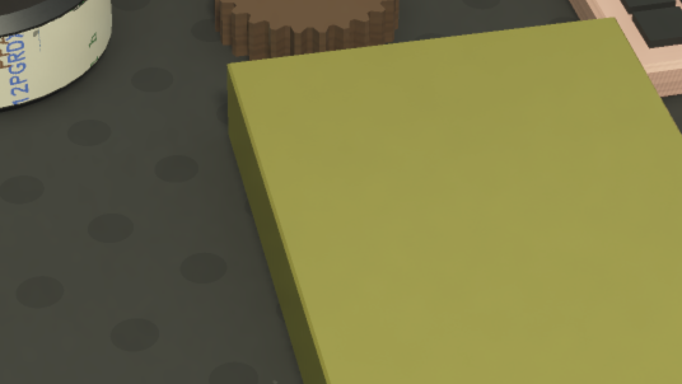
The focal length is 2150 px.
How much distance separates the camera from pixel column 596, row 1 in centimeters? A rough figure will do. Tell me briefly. Roughly 68 centimetres.
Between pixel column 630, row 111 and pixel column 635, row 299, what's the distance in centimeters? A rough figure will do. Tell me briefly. Looks like 8 centimetres.
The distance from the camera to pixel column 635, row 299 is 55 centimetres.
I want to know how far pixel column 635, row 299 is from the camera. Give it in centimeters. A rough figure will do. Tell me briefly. 55 centimetres.
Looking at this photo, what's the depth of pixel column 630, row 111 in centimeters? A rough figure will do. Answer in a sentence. It's 61 centimetres away.
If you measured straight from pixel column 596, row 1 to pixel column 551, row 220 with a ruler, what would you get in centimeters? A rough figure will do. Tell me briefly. Straight line: 13 centimetres.
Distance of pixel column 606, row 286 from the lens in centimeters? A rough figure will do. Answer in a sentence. The camera is 55 centimetres from pixel column 606, row 286.
